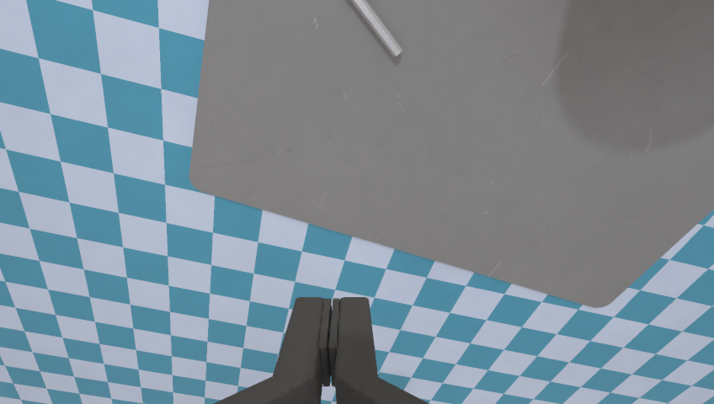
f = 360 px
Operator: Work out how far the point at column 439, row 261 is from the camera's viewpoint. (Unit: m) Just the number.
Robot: 0.221
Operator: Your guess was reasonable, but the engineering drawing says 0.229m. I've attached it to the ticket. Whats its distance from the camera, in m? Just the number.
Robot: 0.229
